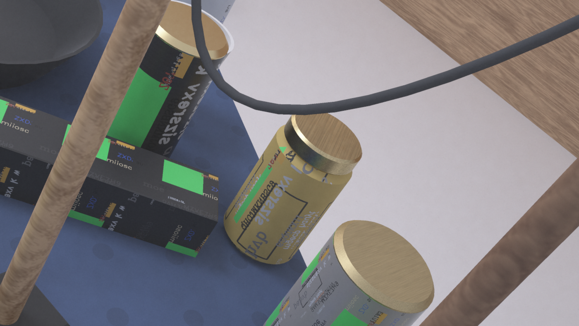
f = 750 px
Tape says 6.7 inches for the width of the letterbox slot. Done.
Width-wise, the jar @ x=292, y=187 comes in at 2.4 inches.
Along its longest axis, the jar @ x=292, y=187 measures 4.9 inches.
